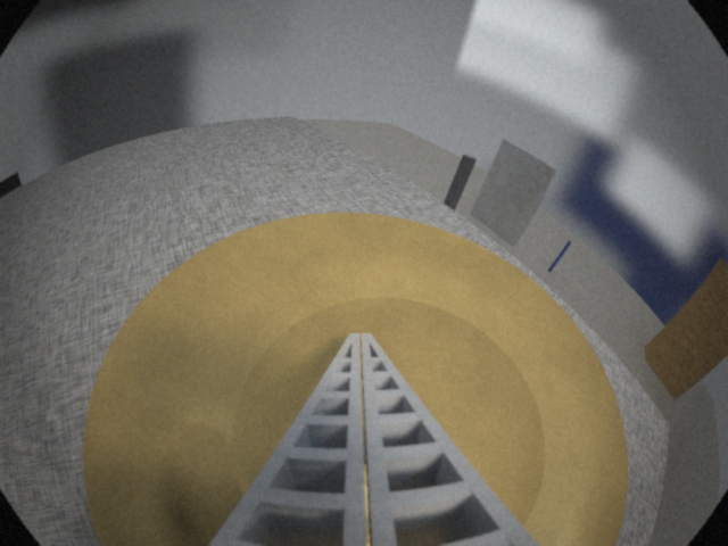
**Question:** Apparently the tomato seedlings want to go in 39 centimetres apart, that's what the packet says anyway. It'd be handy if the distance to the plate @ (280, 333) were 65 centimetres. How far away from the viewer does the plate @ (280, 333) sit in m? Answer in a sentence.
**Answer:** The distance between the lens and the plate @ (280, 333) is 0.115 metres.

